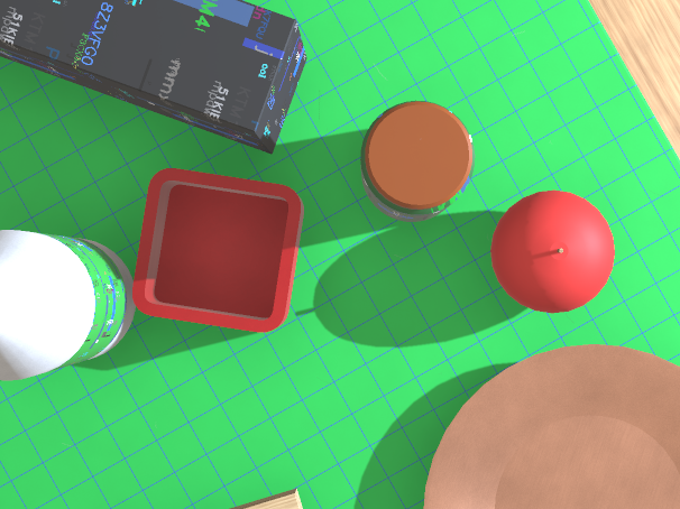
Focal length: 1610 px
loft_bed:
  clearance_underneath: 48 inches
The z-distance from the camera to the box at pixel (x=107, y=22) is 33.4 inches.
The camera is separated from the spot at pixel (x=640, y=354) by 38.2 inches.
